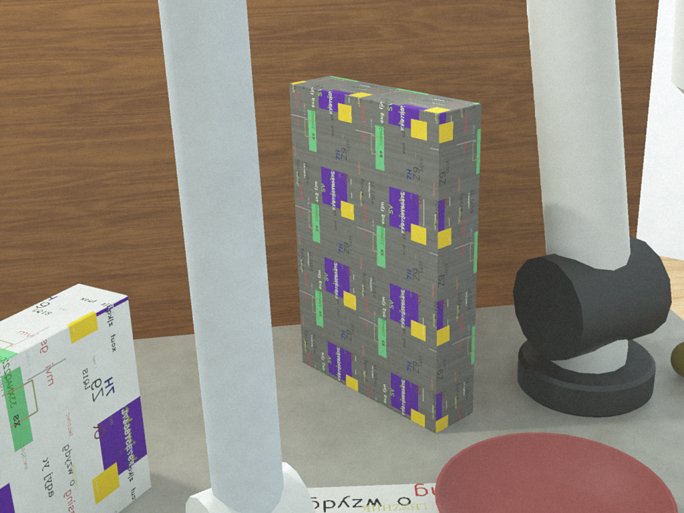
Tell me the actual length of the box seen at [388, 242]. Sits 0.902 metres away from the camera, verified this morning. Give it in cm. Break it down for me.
Distance from the camera = 90.2 cm, as given
Edges: (376, 402), (385, 86)
Span in pixels = √((385 − 376)² + (402 − 86)²) = 316 px
Focal length ≈ 920 px
Physical span = distance from the camera × span in pixels ÷ focal length = 90.2 × 316 ÷ 920 = 31.0 cm
